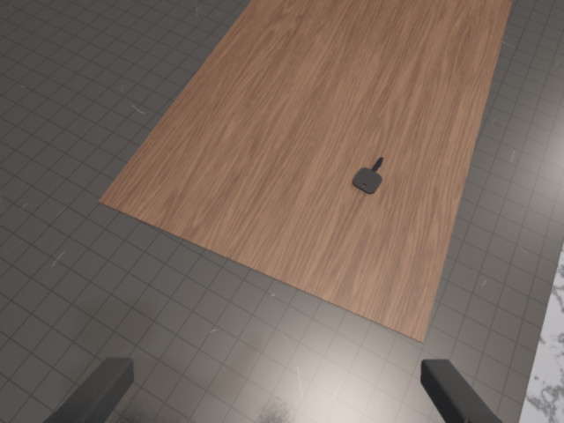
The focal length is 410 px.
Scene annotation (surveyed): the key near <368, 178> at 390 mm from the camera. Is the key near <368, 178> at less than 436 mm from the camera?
Yes

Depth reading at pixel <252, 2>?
511 mm

